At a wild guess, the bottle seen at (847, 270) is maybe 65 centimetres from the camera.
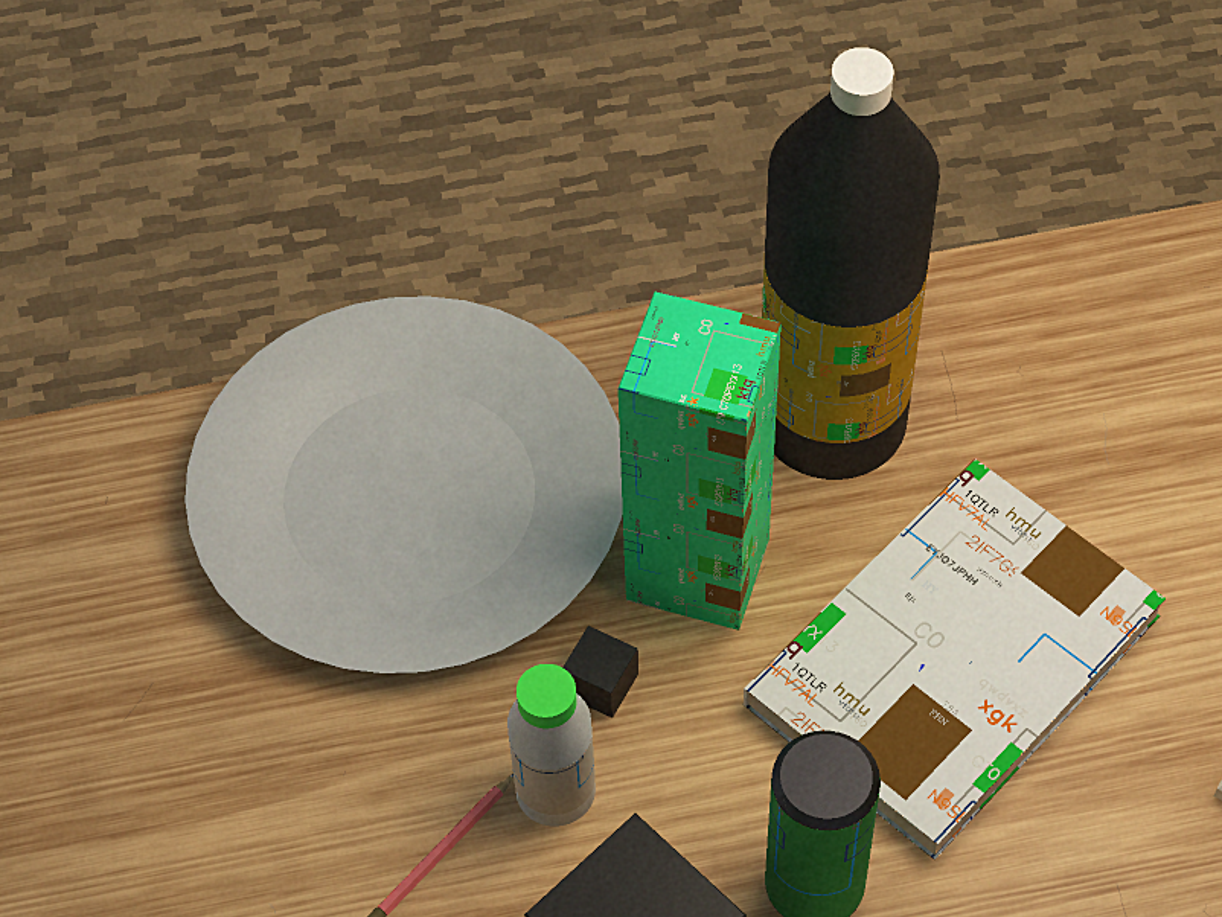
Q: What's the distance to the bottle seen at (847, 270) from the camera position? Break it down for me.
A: True span ≈ 8.4 cm
Edges: (765, 259), (926, 267)
Apparent span = sqrt((926 - 765)^2 + (267 - 259)^2) = 161 px
Focal length ≈ 2650 px
Depth = focal length * true span / apparent span = 2650 * 8.4 / 161 = 138.3 cm
